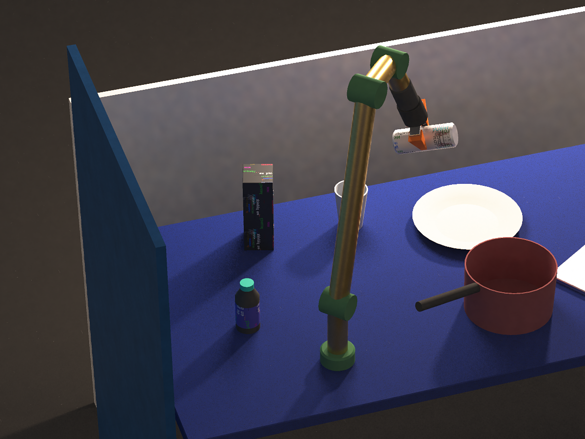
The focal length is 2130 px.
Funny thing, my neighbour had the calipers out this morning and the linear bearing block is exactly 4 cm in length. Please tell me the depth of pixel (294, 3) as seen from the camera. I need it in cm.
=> 706 cm
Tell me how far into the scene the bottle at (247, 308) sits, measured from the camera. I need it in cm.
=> 454 cm
